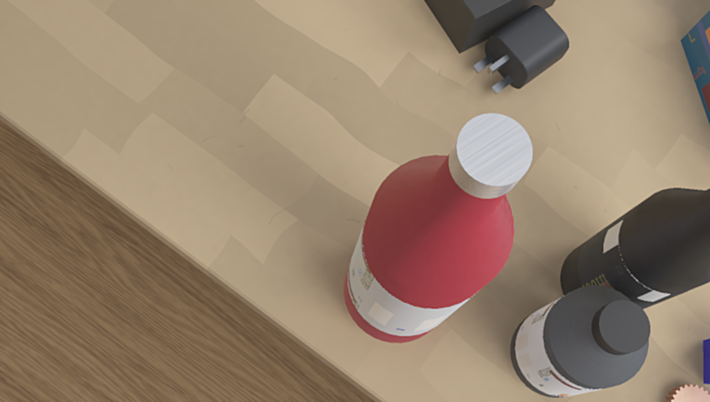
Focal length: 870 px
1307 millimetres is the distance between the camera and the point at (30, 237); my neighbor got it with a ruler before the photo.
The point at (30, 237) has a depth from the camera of 1307 millimetres.
